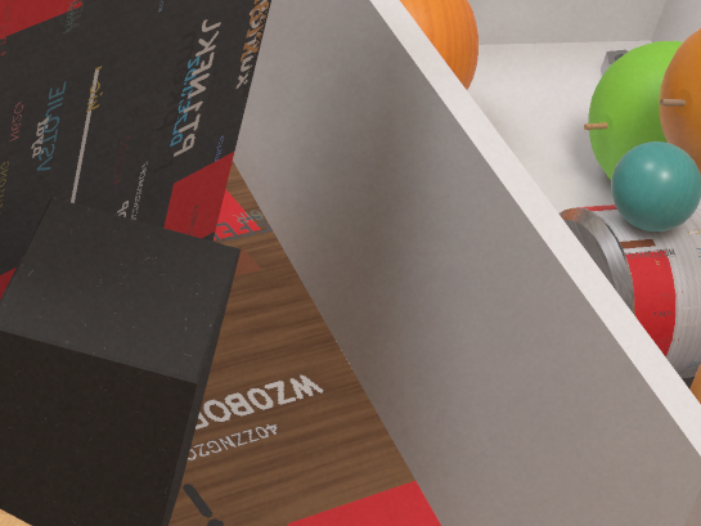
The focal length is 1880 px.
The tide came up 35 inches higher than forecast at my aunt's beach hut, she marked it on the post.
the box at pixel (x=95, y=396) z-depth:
20 inches
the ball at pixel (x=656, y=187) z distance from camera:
25.2 inches
